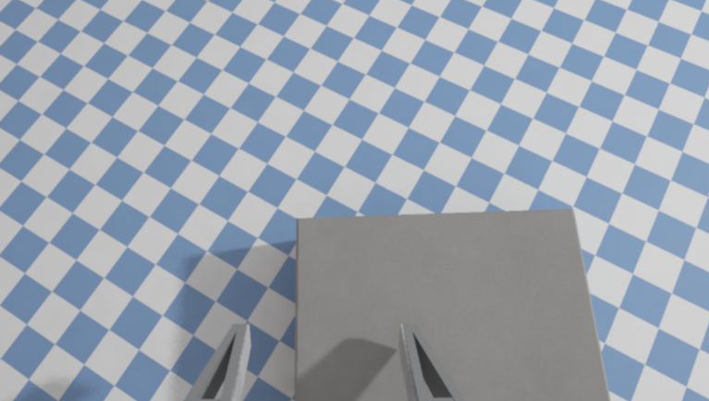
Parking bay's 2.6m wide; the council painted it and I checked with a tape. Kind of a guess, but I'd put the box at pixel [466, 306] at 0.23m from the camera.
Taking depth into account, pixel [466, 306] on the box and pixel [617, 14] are 0.14m apart.
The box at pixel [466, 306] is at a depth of 0.14m.
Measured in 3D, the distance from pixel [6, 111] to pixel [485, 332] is 0.19m.
